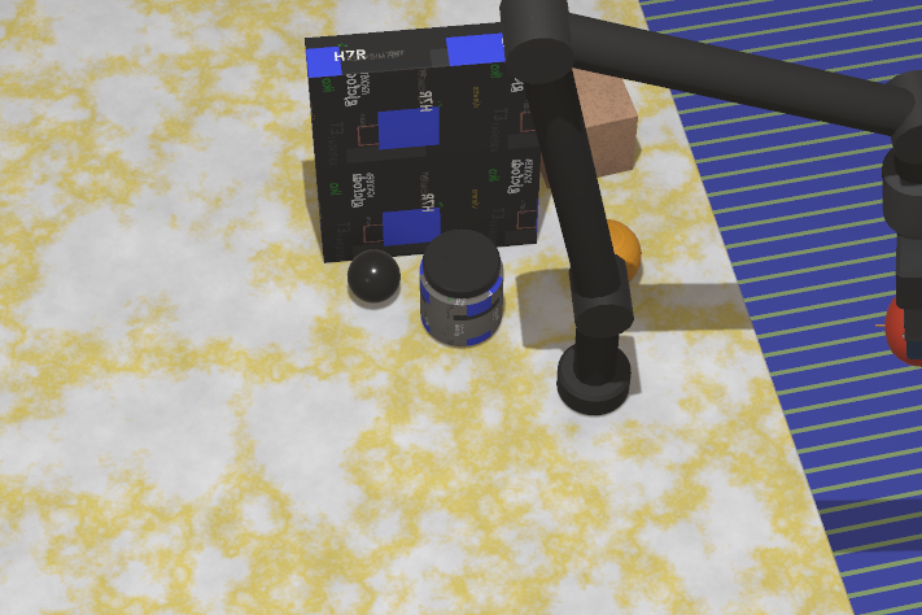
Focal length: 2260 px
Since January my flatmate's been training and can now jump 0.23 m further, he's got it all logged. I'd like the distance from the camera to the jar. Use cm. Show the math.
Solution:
Real size ≈ 8.4 cm
Edges: (420, 288), (502, 288)
Size in pixels = 502 - 420 = 82 px
Depth = focal length × real size / size in pixels = 2260 × 8.4 / 82 = 231.5 cm
